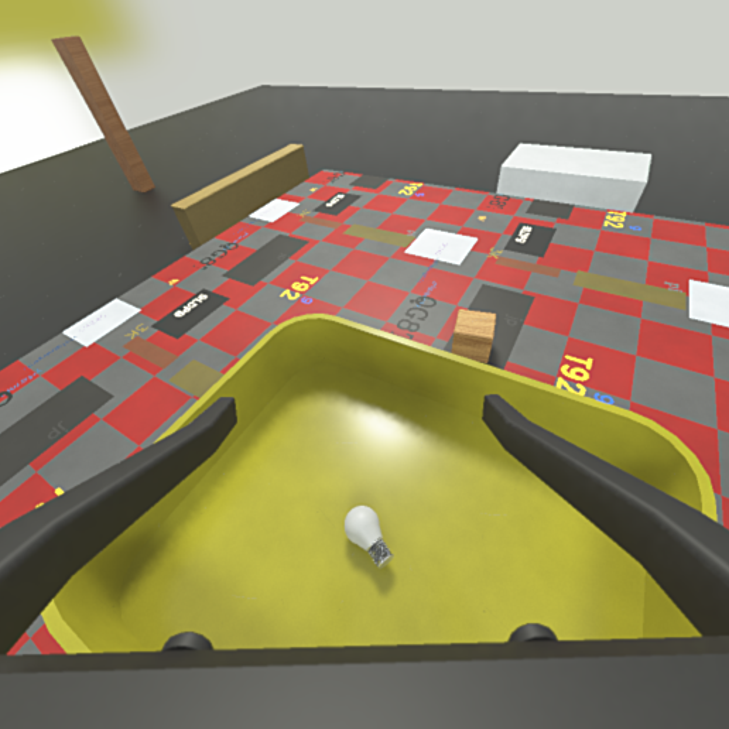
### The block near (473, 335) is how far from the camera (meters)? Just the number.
0.303

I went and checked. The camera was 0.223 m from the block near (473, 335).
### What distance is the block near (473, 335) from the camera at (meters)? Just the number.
0.223

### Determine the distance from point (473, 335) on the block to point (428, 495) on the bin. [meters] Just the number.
0.101

